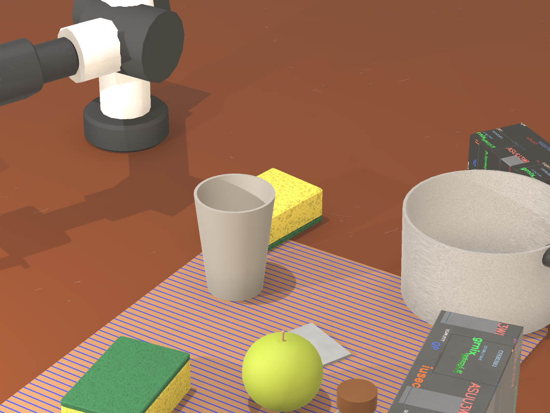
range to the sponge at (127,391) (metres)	1.5
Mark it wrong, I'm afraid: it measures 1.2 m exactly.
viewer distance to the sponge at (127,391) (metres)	1.2
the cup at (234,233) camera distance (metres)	1.3
